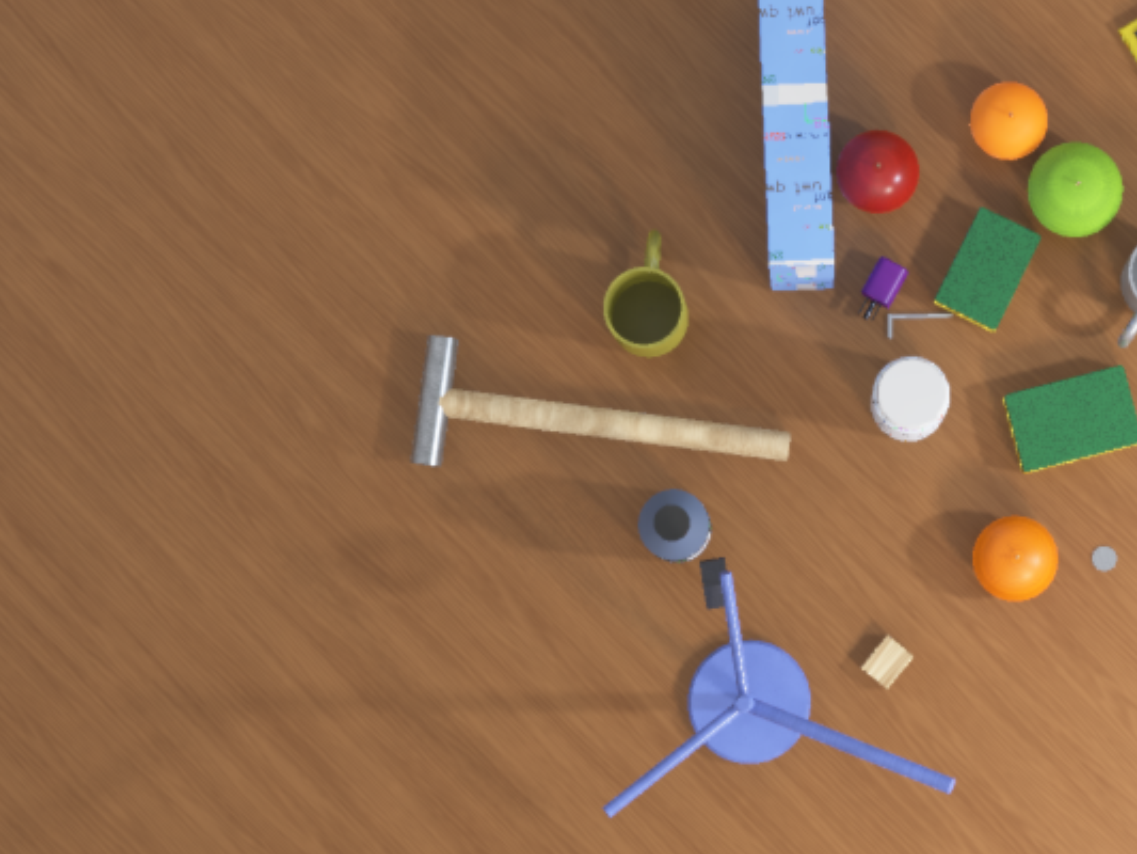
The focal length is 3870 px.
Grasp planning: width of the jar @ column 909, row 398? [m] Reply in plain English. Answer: Measured across, the jar @ column 909, row 398 comes to 0.06m.
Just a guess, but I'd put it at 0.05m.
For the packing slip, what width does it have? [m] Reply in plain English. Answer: The jar @ column 909, row 398 measures 0.06m across.
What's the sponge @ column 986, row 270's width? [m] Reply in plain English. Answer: The width across the sponge @ column 986, row 270 works out to 0.06m.
